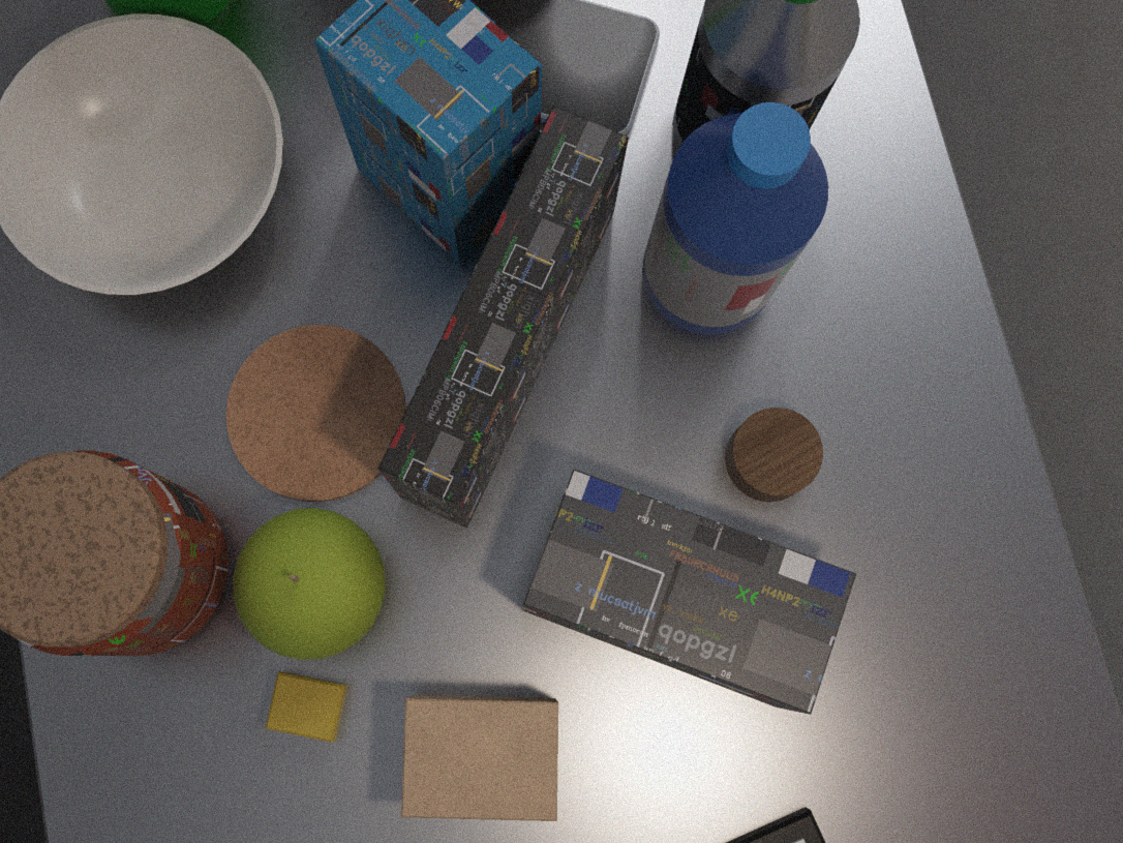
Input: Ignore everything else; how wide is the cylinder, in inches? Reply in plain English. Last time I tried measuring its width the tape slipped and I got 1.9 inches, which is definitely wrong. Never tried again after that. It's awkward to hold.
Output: 1.8 inches
